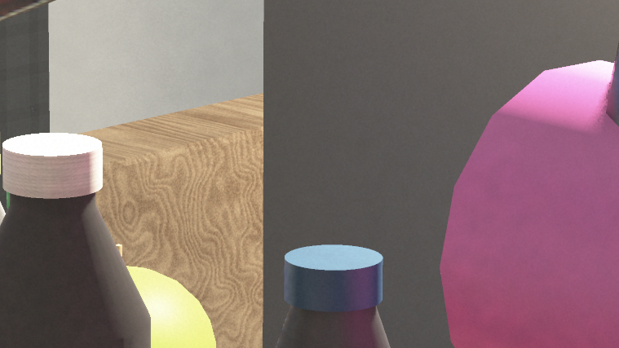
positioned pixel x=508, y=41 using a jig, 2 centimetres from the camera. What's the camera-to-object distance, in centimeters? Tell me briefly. I think there's been a mix-up: it looks like 174.6 centimetres, not 2 centimetres.
